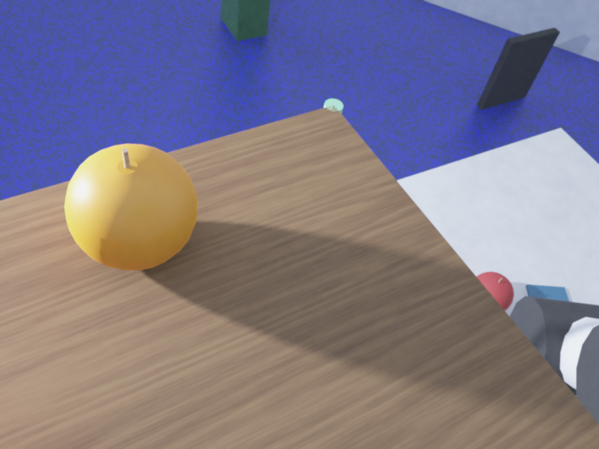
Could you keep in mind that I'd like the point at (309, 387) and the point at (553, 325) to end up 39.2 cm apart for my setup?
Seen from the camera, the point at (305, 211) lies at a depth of 33.4 cm.
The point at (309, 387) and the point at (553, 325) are 45.6 cm apart.
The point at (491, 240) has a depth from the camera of 100.1 cm.
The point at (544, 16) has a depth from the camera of 296.6 cm.
